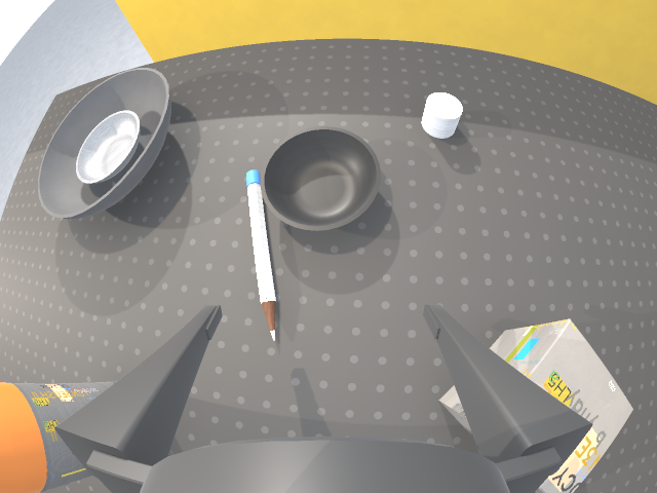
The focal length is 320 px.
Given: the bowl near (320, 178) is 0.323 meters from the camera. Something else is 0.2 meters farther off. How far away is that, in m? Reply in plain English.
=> It works out to 0.523 meters.
